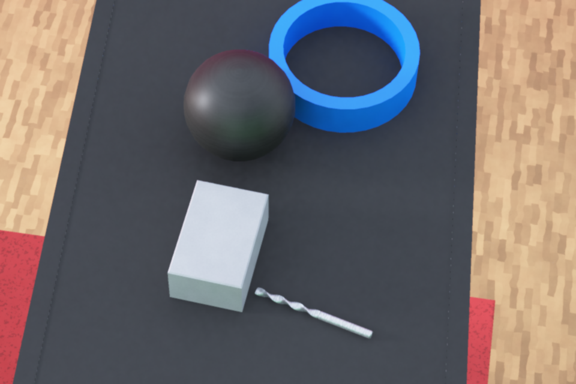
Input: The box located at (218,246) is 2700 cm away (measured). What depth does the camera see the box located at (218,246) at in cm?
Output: I think there's been a mix-up: it looks like 87 cm, not 2700 cm.
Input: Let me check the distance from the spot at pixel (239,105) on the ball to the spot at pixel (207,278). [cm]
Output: 10 cm or so.
